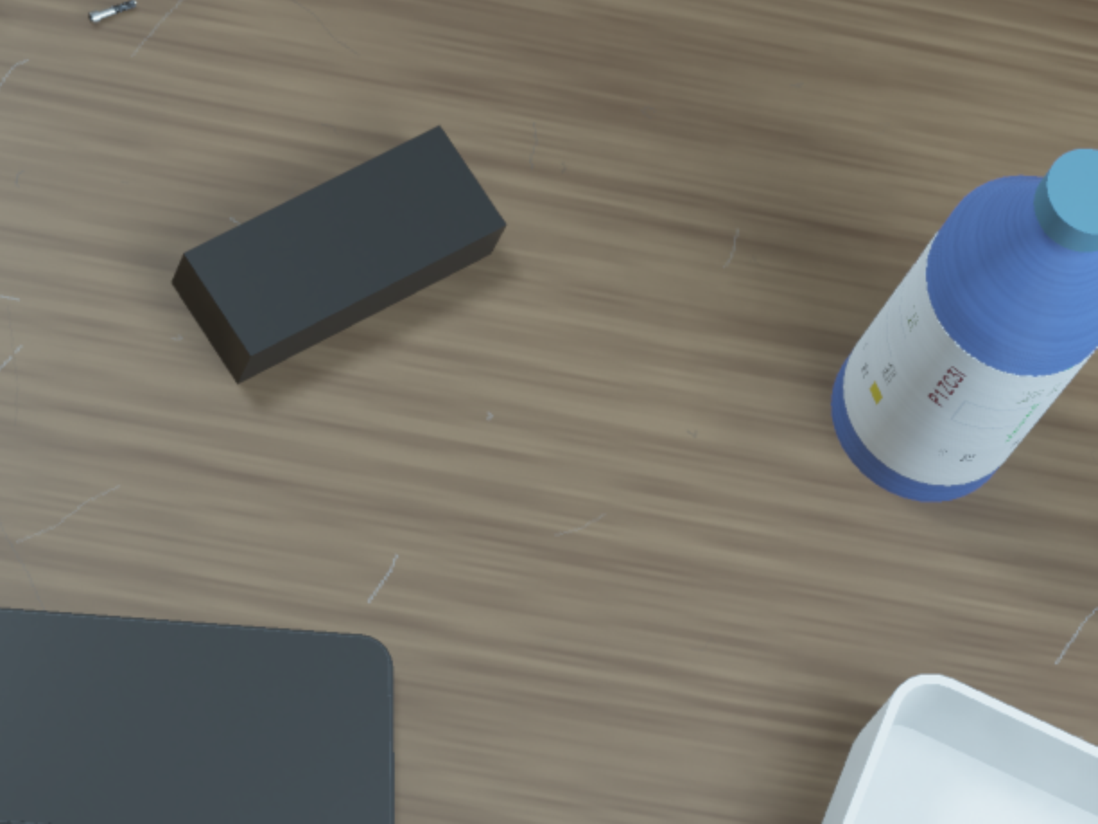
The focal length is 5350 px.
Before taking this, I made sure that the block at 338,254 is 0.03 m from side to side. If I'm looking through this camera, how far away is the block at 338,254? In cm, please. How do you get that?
Real size = 3.0 cm (given)
Edge pixels: (307, 191), (370, 314)
Size in pixels = sqrt((370 - 307)^2 + (314 - 191)^2) = 138 px
Distance = focal length * real size / size in pixels = 5350 * 3.0 / 138 = 116.3 cm
